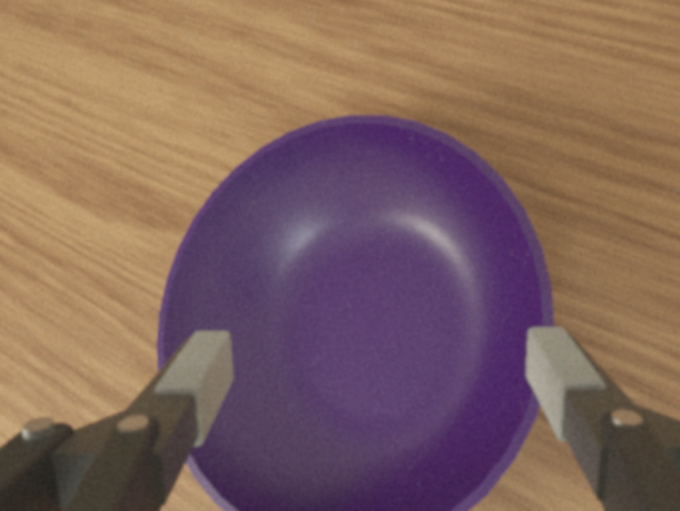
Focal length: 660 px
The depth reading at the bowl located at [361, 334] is 23.5 centimeters.
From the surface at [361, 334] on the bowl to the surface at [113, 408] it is 12 centimeters.
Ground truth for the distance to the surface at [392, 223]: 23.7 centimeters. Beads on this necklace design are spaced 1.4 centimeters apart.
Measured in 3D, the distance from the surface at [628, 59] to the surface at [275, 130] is 13.9 centimeters.
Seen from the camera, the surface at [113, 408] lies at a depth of 28.4 centimeters.
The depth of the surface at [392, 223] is 23.7 centimeters.
